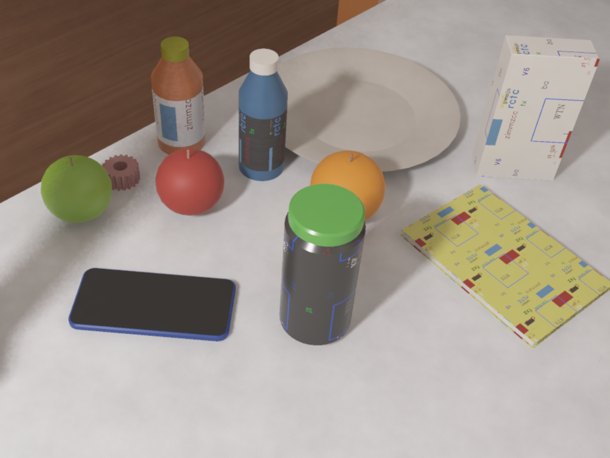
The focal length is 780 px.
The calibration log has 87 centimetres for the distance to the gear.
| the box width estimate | 10 centimetres |
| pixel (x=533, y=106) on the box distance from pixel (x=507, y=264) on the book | 17.9 centimetres |
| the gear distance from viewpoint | 87 centimetres |
